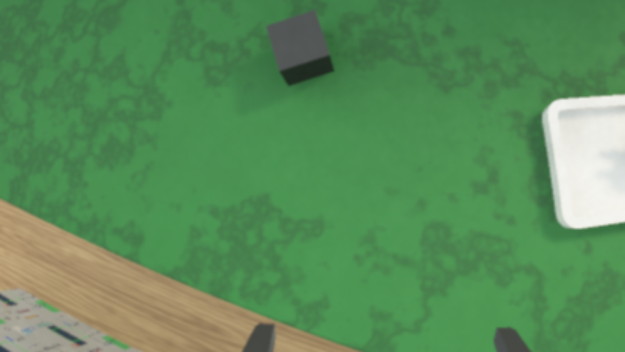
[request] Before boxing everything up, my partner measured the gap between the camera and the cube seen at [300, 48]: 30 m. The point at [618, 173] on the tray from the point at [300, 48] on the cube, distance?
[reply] about 21.8 cm
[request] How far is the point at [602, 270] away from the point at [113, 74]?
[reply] about 36.2 cm
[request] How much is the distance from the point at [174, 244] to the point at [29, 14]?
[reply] about 23.4 cm
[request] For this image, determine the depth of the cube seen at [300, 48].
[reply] It looks closer to 29.6 cm, so I'd double-check that 30 m.
